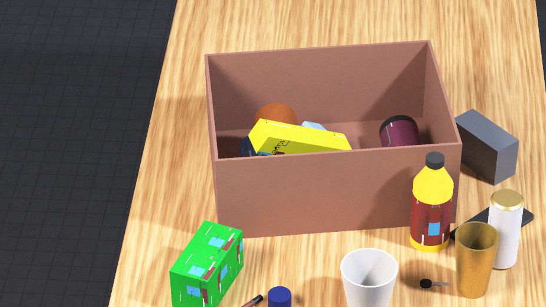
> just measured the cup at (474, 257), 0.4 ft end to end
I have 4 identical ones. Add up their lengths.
1.6 ft
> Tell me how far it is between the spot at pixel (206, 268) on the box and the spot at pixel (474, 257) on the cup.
1.3 ft
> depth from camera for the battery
7.5 ft
